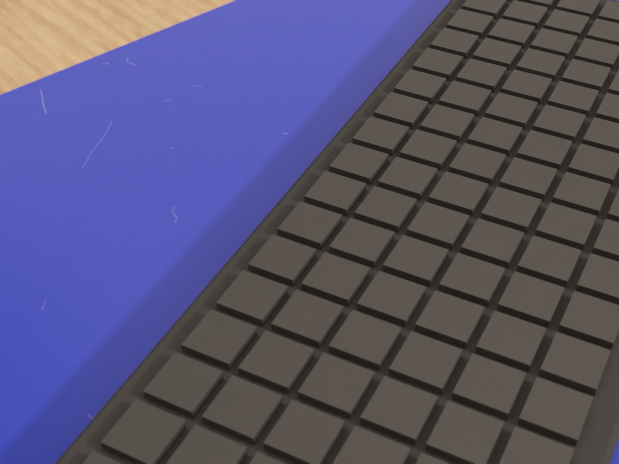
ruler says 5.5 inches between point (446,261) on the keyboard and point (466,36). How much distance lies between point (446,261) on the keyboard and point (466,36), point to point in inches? 5.5 inches
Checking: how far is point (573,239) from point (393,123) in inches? 3.4 inches
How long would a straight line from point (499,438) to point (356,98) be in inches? 7.4 inches
